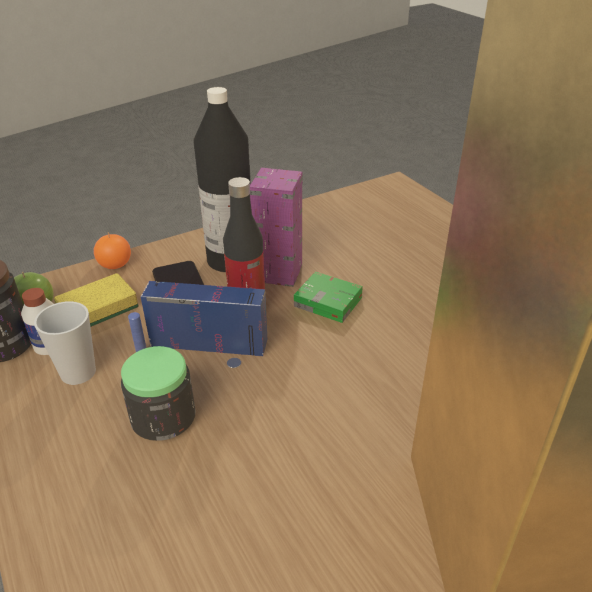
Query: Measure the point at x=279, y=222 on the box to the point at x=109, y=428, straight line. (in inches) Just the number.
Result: 16
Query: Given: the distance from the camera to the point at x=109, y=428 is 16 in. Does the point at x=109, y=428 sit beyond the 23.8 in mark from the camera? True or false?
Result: False.
